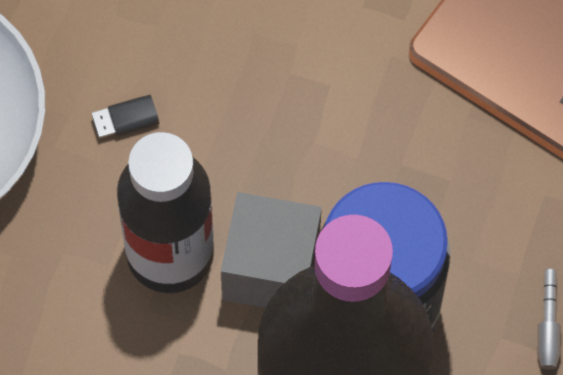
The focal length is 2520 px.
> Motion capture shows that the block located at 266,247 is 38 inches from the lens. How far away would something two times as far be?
76 inches
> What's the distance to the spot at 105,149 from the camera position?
40 inches
